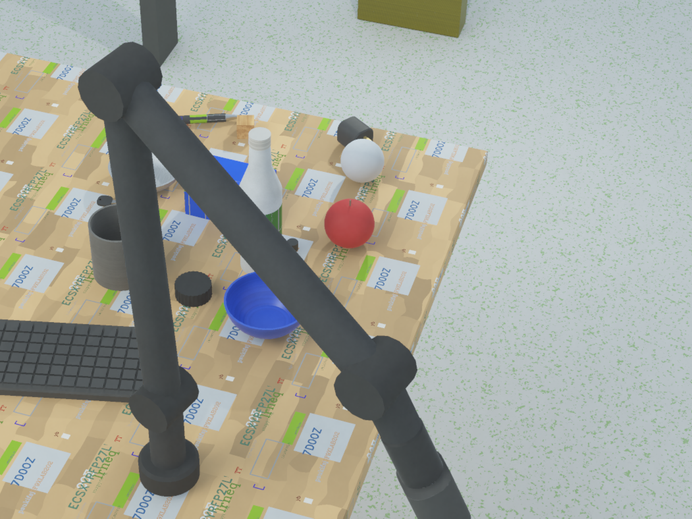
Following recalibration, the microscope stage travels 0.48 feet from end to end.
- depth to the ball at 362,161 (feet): 7.2
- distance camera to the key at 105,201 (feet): 7.2
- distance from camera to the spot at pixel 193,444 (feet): 5.9
